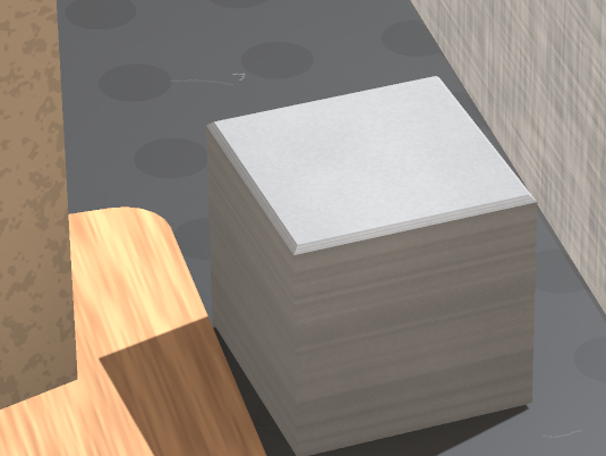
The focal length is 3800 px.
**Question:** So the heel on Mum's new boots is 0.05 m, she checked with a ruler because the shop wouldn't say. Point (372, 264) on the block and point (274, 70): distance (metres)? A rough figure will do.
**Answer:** Roughly 0.13 m.

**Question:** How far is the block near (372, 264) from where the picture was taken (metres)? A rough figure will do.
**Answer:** Roughly 0.65 m.

